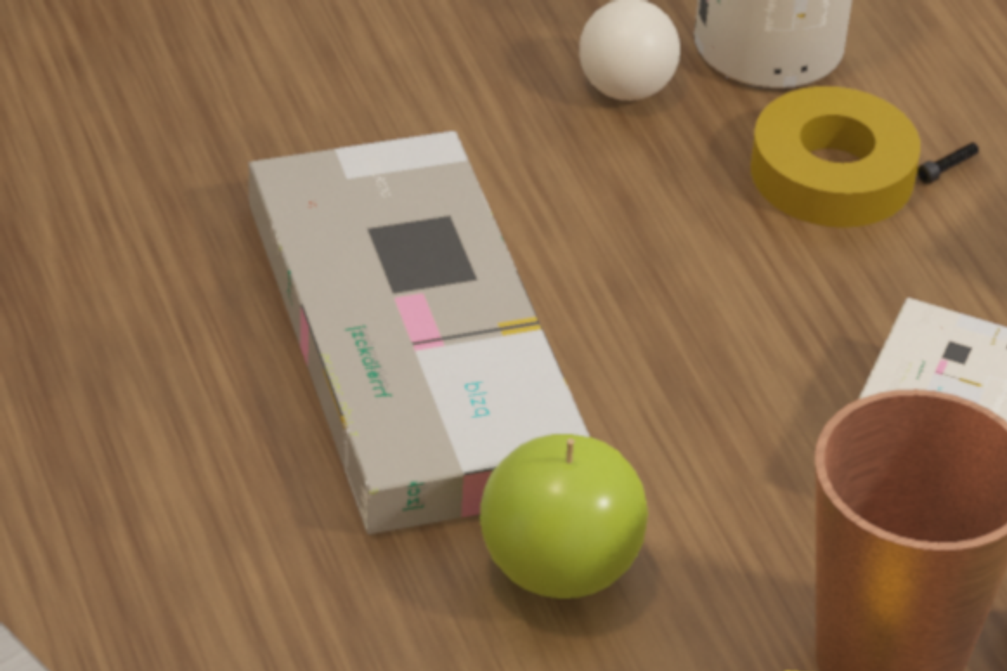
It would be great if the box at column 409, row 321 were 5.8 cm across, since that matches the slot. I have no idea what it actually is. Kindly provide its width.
approx. 9 cm

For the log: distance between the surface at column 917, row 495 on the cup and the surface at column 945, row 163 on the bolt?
approx. 25.1 cm

